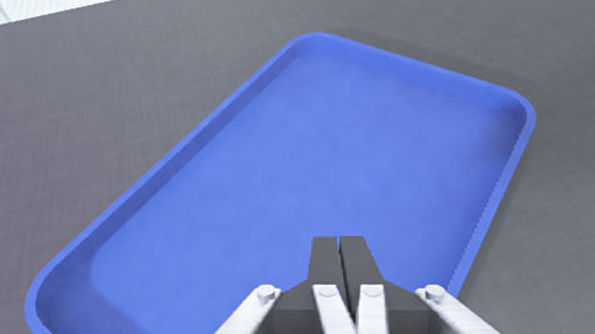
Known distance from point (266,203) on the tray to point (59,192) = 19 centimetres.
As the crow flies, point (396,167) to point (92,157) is 28 centimetres.
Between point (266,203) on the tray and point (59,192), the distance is 19 centimetres.
